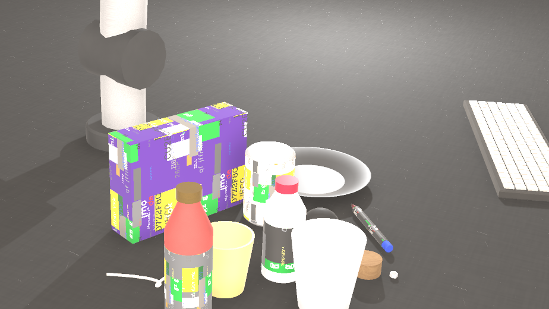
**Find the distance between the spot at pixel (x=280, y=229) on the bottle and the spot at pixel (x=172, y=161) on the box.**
20.2 cm.

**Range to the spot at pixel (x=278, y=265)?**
105.1 cm.

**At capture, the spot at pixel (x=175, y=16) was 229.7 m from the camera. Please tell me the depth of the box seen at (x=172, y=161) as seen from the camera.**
113.2 cm.

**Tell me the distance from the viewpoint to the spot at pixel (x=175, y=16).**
About 229.7 cm, going by the photo. Is 229.7 m a typo?

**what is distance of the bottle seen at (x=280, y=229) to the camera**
102.9 cm.

